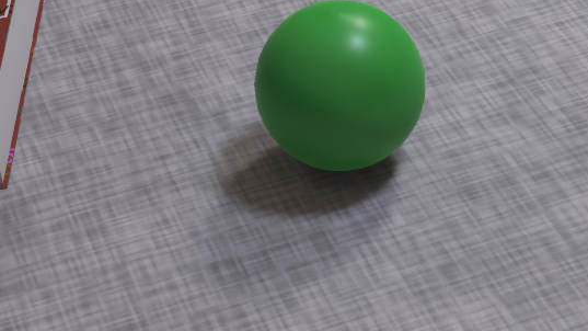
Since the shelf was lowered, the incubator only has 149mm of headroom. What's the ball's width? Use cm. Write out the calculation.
Distance ≈ 59.7 cm
Edge pixels: (258, 112), (419, 58)
Span in pixels = √((419 - 258)² + (112 - 58)²) = 170 px
Focal length ≈ 1830 px
True span = distance · span in pixels / focal length = 59.7 · 170 / 1830 = 5.5 cm
